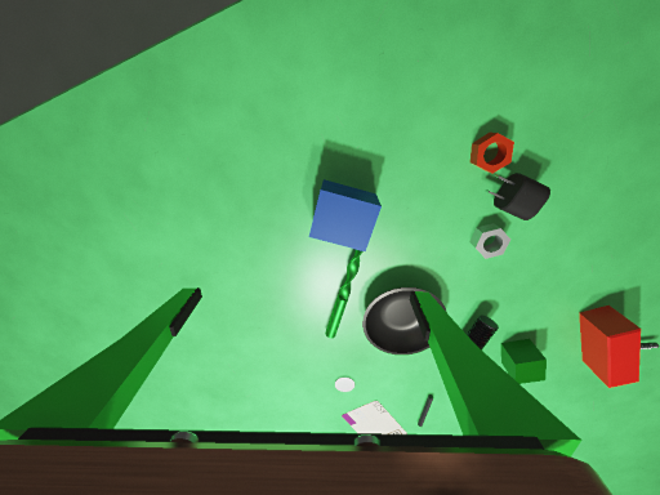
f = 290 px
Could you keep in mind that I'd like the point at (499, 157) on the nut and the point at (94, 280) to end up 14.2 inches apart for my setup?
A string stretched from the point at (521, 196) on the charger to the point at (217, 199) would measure 9.8 inches.
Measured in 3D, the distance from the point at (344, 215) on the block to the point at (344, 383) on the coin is 8.8 inches.
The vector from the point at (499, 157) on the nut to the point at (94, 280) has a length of 15.6 inches.
